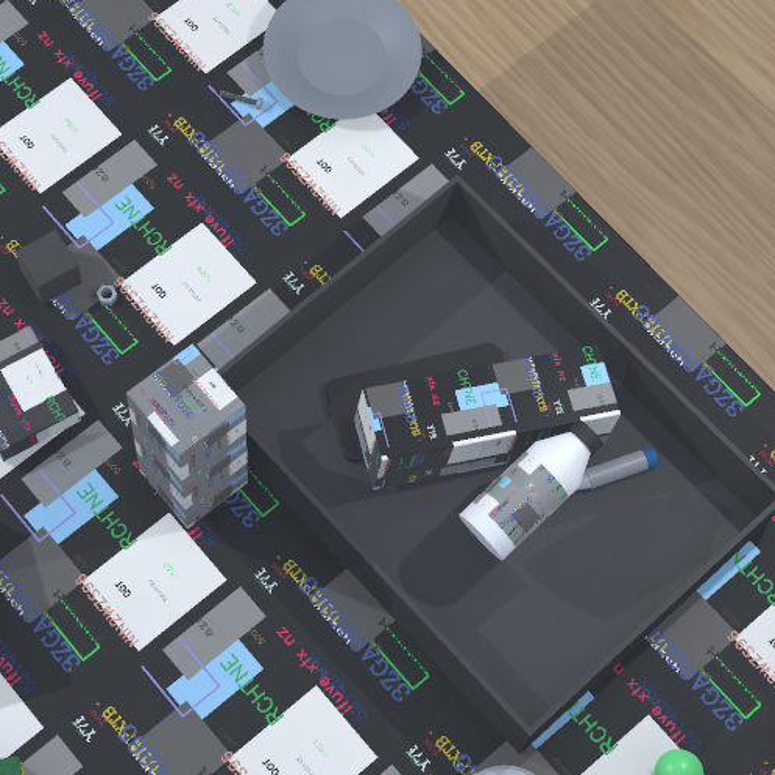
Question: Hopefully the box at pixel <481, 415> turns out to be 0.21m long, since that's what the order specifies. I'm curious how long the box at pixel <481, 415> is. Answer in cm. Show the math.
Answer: Depth ~ 181.5 cm
Edges: (361, 440), (612, 391)
Size in the image = sqrt((612 - 361)**2 + (440 - 391)**2) = 256 px
Focal length ~ 2140 px
Real size = depth * size in the image / focal length = 181.5 * 256 / 2140 = 21.7 cm
